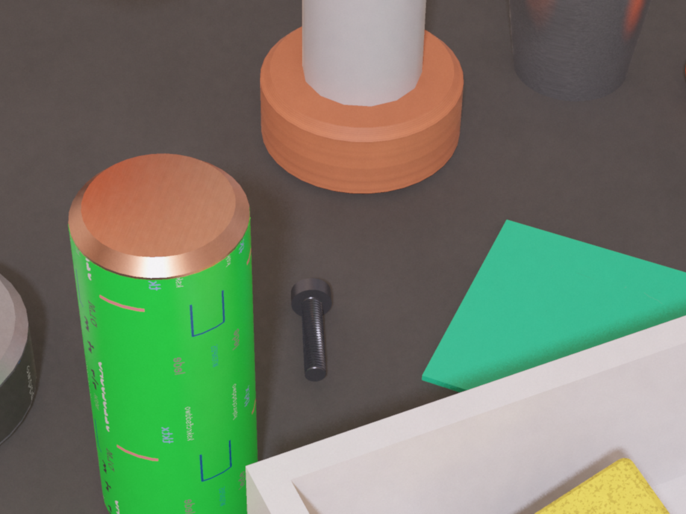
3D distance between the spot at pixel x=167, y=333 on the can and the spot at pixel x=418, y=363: 16 centimetres
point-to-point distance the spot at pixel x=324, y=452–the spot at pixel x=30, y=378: 14.7 centimetres
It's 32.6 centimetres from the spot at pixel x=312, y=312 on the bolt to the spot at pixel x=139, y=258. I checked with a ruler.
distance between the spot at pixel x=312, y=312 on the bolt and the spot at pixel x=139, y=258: 32.6 centimetres
